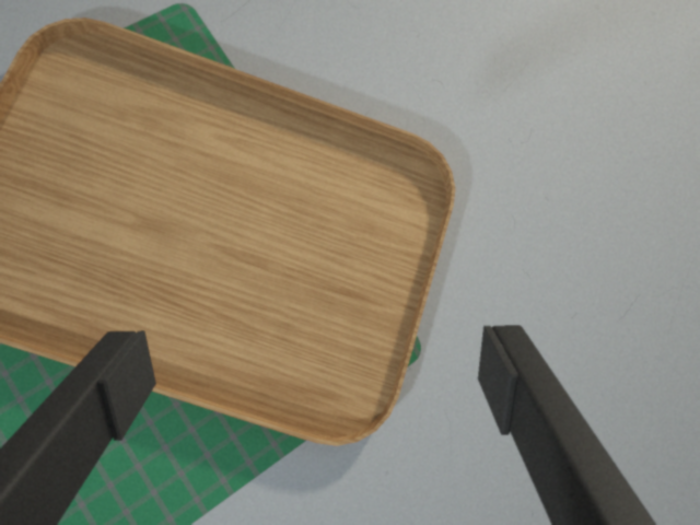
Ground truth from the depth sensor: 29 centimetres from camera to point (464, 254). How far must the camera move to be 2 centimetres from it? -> 27 centimetres
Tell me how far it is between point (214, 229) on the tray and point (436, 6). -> About 21.7 centimetres
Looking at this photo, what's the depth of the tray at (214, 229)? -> About 27.1 centimetres
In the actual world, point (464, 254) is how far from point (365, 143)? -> About 9.3 centimetres
